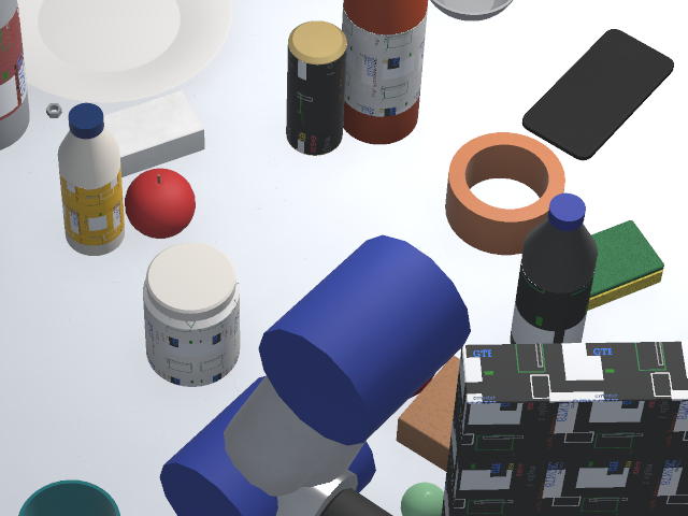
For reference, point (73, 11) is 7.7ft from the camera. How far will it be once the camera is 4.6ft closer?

3.1ft

